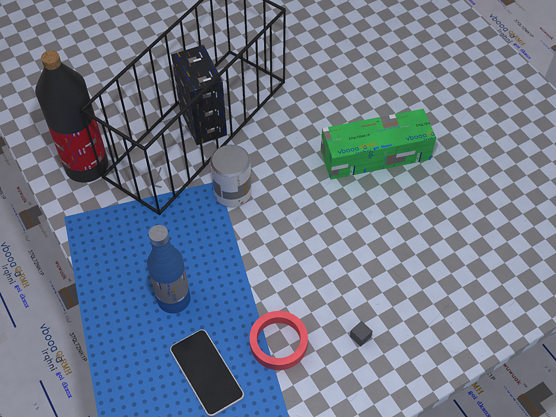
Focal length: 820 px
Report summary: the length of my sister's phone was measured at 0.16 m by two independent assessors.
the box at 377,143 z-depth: 1.6 m
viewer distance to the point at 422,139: 1.6 m
